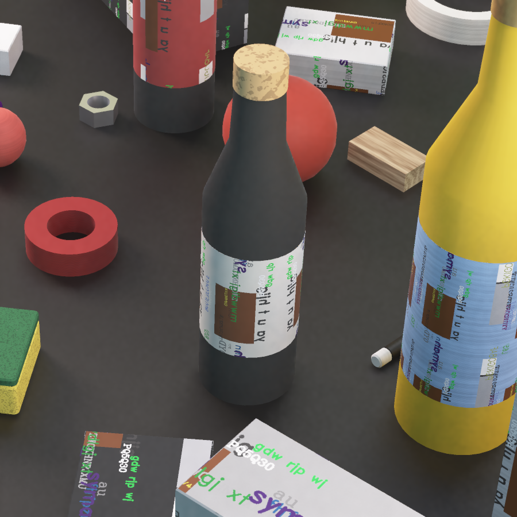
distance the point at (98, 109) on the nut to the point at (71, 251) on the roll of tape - 17.1 cm.
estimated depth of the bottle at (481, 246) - 88.5 cm.
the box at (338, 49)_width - 8.9 cm.
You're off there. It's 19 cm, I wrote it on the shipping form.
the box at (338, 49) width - 19 cm.
